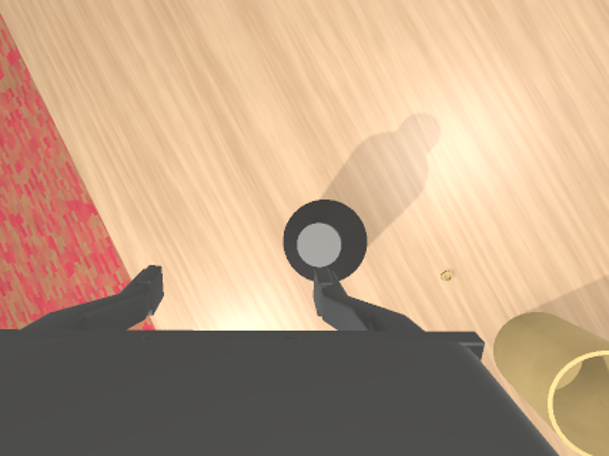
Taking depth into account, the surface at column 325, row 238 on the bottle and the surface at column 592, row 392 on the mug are 28 cm apart.
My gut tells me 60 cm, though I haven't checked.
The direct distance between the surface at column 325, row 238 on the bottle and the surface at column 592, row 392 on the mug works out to 28 cm.
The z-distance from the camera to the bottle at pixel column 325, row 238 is 26 cm.
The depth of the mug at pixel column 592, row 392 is 34 cm.
